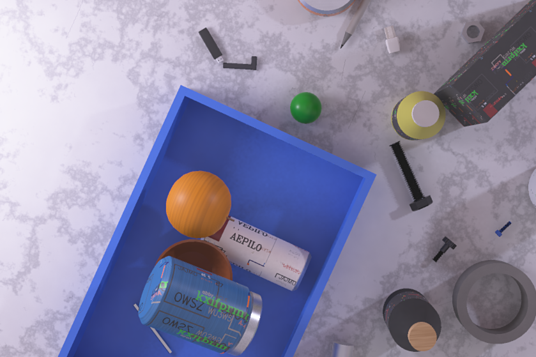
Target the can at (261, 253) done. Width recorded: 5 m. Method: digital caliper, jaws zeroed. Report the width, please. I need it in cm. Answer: Roughly 5 centimetres. The 5 m figure must have the wrong number or unit.
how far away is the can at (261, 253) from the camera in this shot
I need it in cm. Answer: 155 centimetres
